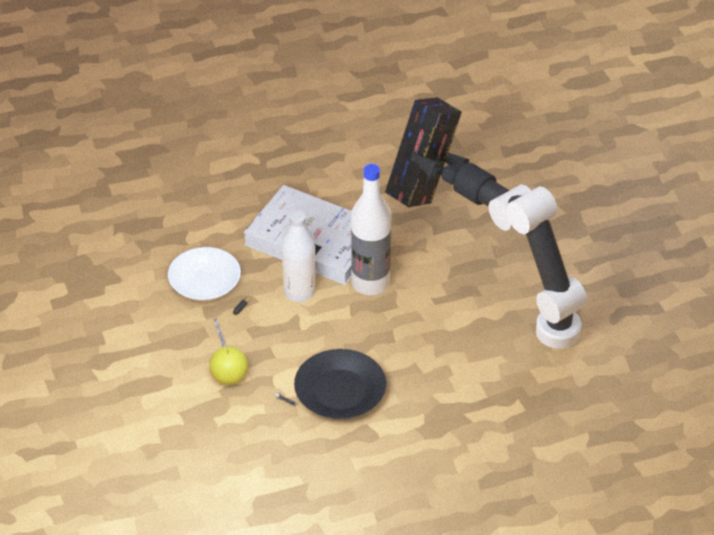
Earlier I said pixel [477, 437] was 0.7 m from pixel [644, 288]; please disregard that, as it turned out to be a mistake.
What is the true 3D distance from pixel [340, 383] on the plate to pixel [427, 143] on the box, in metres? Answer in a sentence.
Taking depth into account, pixel [340, 383] on the plate and pixel [427, 143] on the box are 0.51 m apart.
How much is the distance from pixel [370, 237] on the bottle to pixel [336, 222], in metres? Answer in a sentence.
The straight-line distance between pixel [370, 237] on the bottle and pixel [336, 222] is 0.22 m.
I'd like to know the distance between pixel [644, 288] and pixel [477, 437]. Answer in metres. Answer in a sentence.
Measured point to point, pixel [644, 288] and pixel [477, 437] are 0.51 m apart.
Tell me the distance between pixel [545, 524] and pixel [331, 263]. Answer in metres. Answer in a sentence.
The direct distance between pixel [545, 524] and pixel [331, 263] works out to 0.72 m.
